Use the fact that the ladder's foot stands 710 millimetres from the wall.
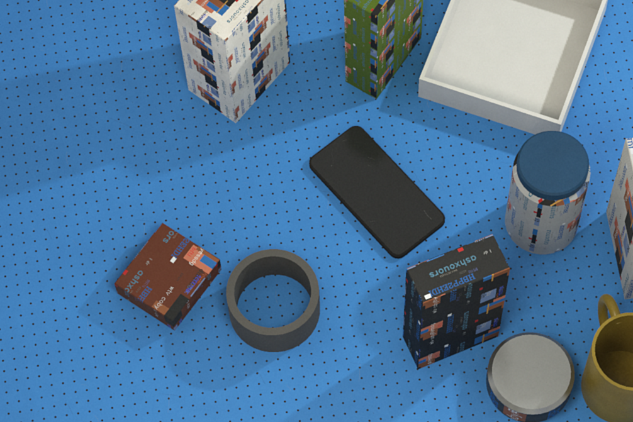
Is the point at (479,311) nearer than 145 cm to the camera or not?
nope
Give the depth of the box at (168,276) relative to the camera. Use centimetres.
201
